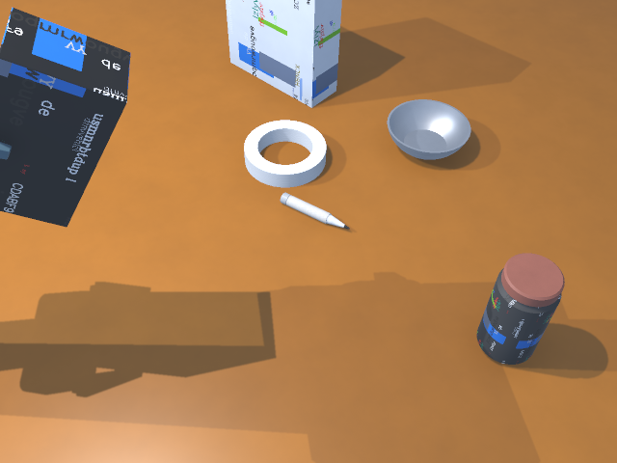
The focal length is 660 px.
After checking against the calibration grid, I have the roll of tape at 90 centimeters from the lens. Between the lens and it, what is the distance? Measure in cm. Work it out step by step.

Depth ≈ 90.0 cm (from the question)
No estimate is needed, so the answer is 90.0 cm.
